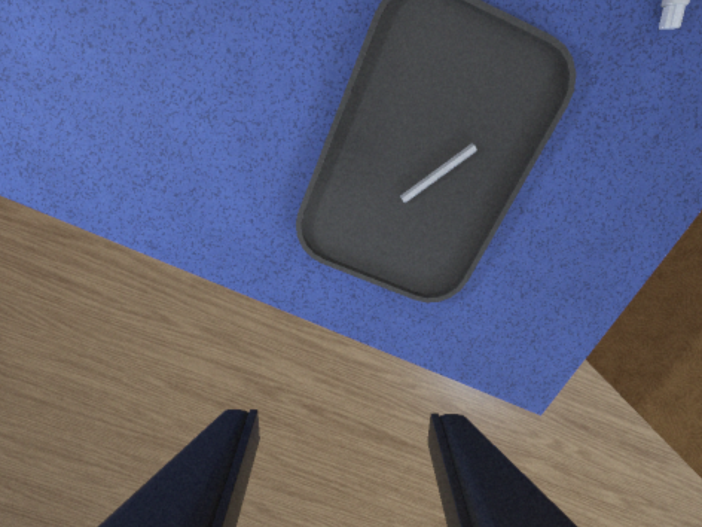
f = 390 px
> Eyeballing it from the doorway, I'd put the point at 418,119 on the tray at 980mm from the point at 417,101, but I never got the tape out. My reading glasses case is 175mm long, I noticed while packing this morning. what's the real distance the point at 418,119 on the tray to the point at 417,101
Just about 14mm.
